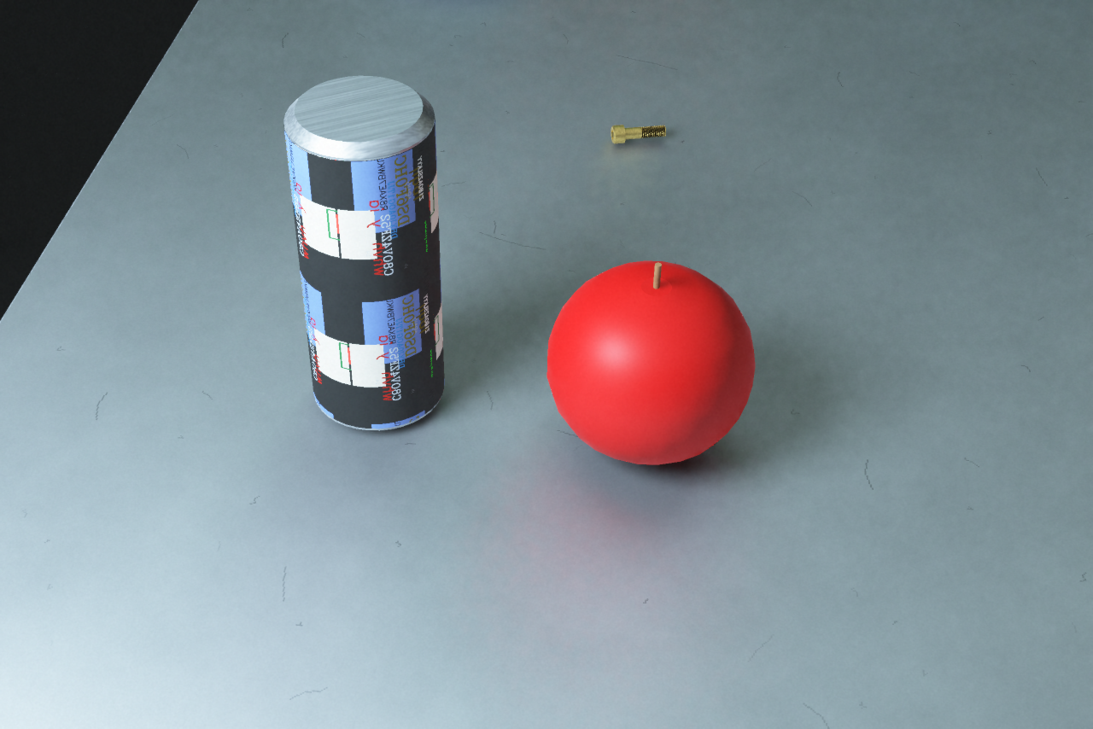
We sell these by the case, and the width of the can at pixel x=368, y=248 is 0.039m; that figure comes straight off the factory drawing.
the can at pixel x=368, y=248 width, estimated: 0.039m.
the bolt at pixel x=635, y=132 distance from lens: 0.576m.
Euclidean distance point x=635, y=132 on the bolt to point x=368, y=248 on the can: 0.197m.
